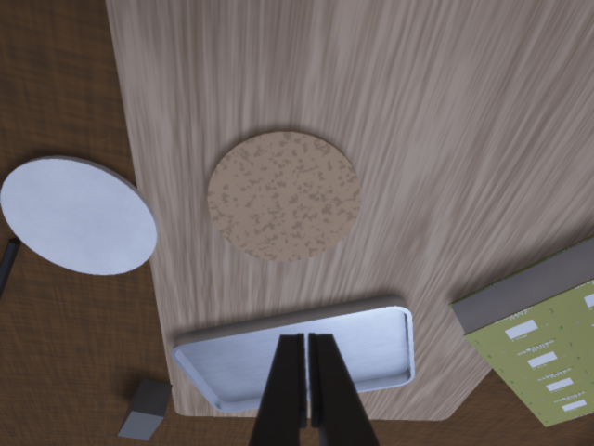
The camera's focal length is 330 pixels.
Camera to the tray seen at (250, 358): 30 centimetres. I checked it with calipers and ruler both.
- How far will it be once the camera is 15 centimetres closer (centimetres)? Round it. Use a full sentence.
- That would be 15 centimetres.
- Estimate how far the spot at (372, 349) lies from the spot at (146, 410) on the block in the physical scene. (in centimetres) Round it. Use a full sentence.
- The Euclidean distance from the spot at (146, 410) on the block to the spot at (372, 349) measures 21 centimetres.
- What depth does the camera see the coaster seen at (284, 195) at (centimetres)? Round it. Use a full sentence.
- The z-distance from the camera to the coaster seen at (284, 195) is 20 centimetres.
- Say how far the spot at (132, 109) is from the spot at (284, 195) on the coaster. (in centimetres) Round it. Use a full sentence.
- The direct distance between the spot at (284, 195) on the coaster and the spot at (132, 109) works out to 9 centimetres.
